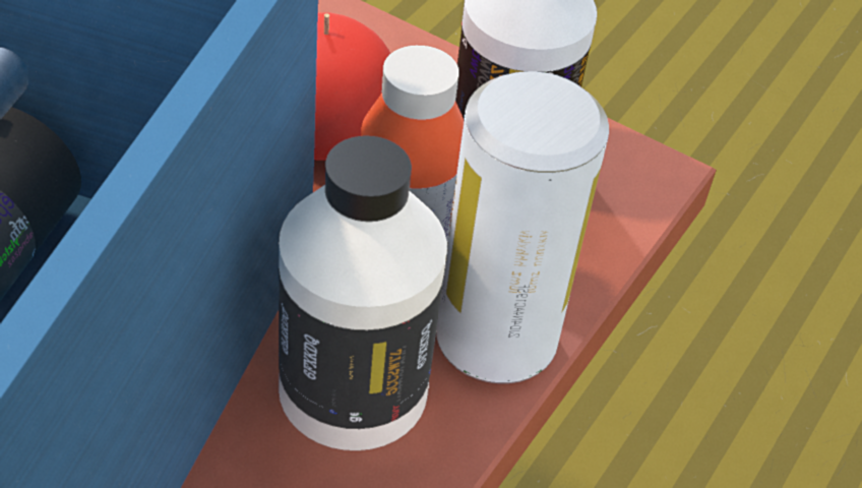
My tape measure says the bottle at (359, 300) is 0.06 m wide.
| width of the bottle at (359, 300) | 0.06 m |
